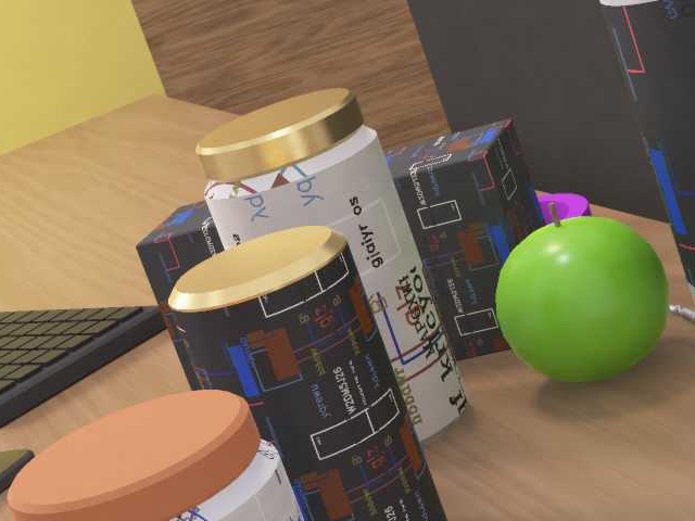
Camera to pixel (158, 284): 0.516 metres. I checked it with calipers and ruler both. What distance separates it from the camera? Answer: 0.516 metres
